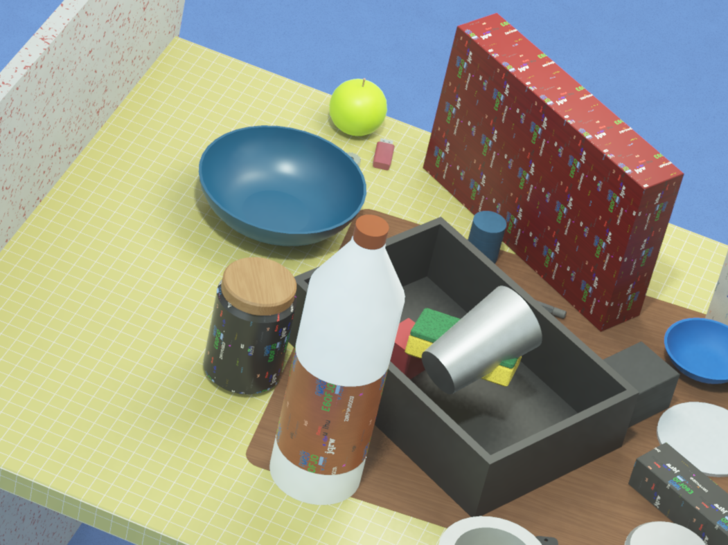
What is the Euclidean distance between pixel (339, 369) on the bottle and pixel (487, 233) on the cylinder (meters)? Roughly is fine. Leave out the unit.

0.4

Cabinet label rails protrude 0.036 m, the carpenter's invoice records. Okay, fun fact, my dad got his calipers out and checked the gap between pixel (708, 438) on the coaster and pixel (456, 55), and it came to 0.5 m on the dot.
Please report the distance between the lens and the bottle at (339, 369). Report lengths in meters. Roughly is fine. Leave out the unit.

2.8

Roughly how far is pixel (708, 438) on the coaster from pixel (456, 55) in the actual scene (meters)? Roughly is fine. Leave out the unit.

0.5

